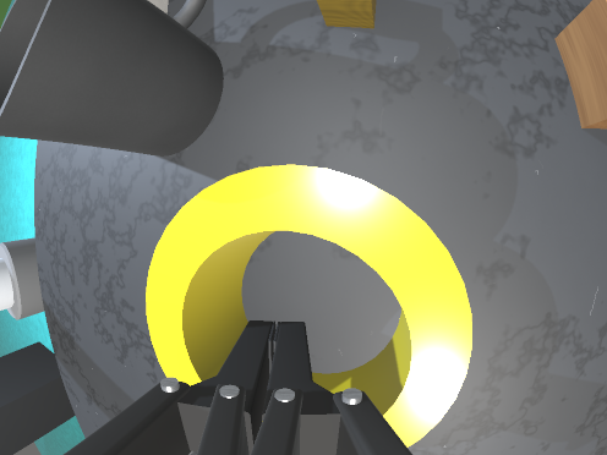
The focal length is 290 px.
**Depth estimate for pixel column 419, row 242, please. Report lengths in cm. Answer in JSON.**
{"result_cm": 7.1}

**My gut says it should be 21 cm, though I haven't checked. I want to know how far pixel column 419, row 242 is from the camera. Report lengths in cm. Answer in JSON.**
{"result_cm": 7.1}

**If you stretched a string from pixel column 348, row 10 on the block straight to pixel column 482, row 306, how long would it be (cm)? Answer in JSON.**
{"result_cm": 14.1}

